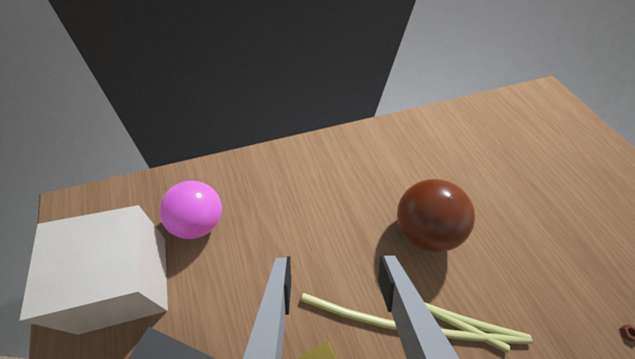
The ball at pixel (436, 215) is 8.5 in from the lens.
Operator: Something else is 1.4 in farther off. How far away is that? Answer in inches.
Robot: That comes to 9.9 in.
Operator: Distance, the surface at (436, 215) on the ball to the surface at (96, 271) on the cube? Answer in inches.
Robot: I get 8.3 in.
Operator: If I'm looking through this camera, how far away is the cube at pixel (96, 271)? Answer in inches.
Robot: The camera is 6.7 in from the cube at pixel (96, 271).
